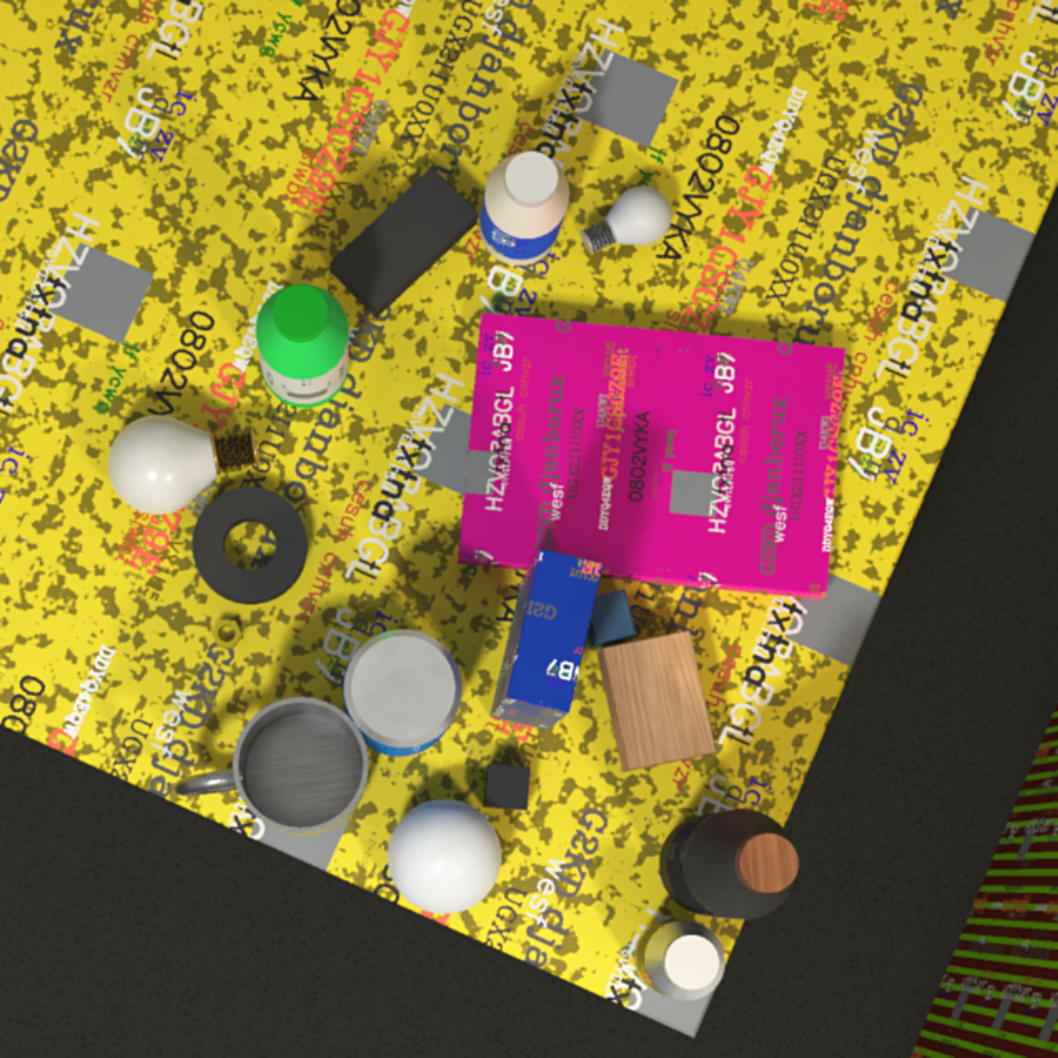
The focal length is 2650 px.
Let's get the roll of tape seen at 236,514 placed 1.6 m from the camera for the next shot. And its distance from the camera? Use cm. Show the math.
True size ~ 6.9 cm
Edges: (192, 545), (306, 545)
Size in pixels = 306 - 192 = 114 px
Depth = focal length * true size / size in pixels = 2650 * 6.9 / 114 = 160.4 cm
